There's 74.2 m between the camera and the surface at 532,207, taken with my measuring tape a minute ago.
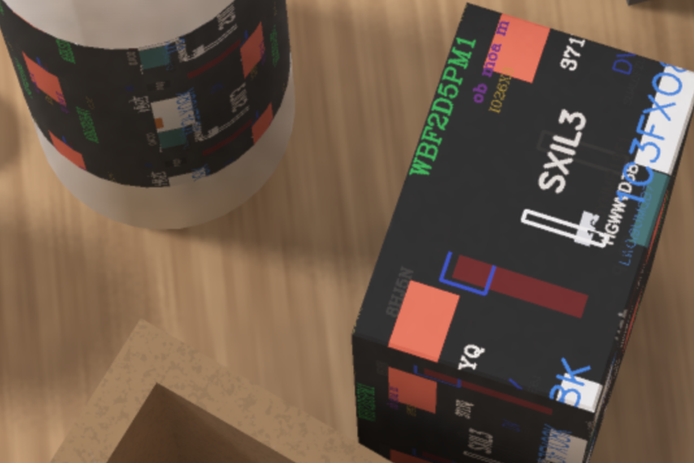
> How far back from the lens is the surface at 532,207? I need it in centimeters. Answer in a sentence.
About 74.2 cm, going by the photo. Is 74.2 m a typo?
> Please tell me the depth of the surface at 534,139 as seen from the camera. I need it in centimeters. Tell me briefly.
Estimated at 74.7 cm.
